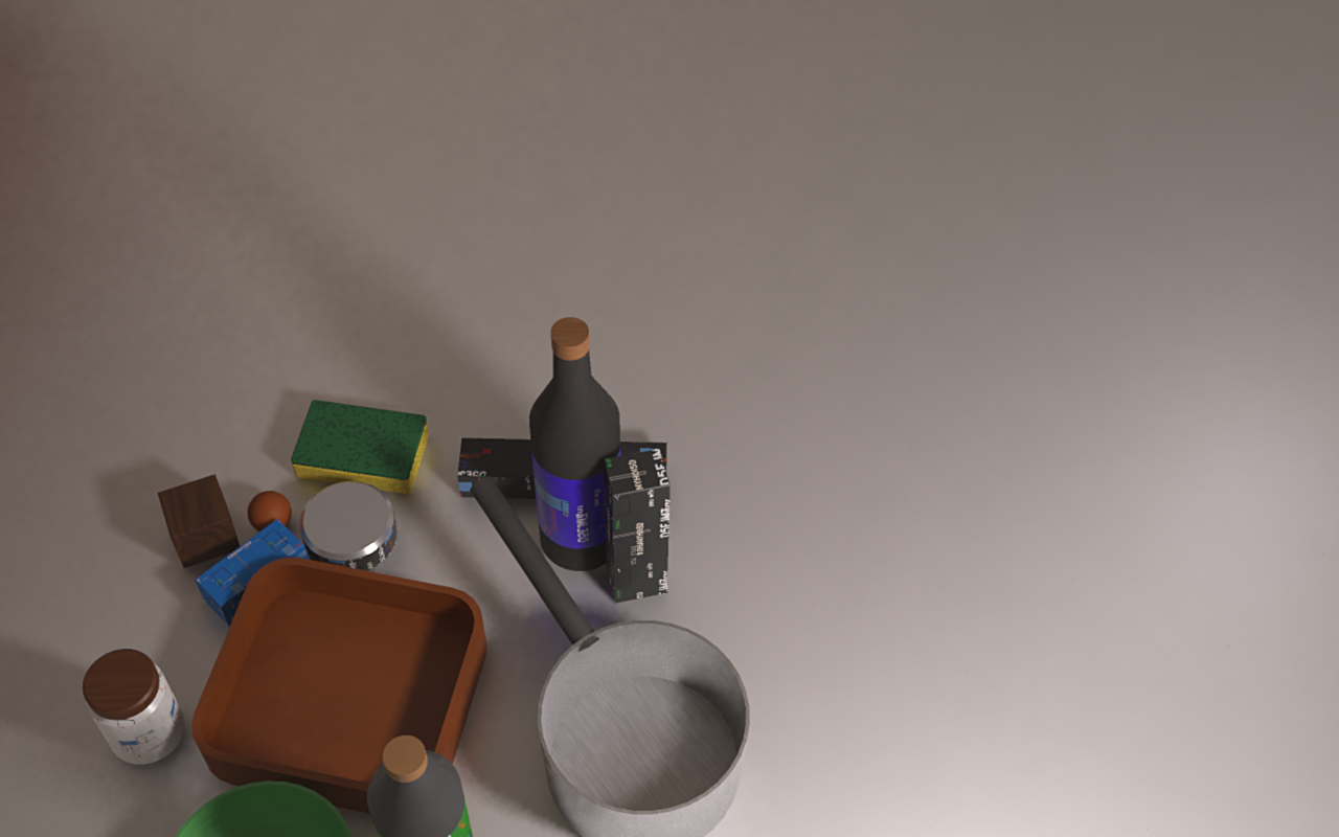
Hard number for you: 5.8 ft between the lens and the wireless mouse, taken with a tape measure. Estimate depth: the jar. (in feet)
4.3 ft
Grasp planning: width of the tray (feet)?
0.7 ft
